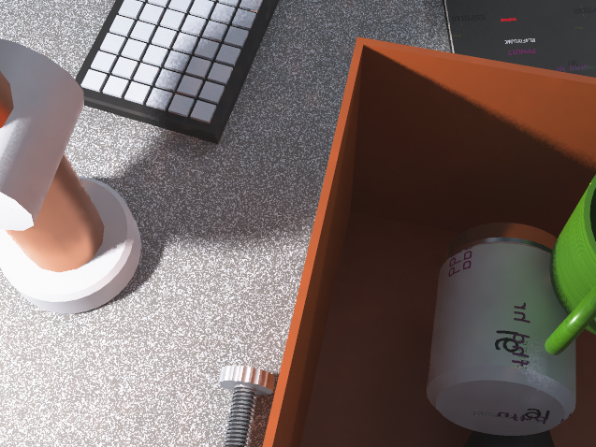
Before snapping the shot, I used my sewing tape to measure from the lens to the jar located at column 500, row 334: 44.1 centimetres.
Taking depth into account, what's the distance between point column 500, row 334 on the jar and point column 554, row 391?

4 centimetres

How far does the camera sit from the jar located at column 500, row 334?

44.1 centimetres

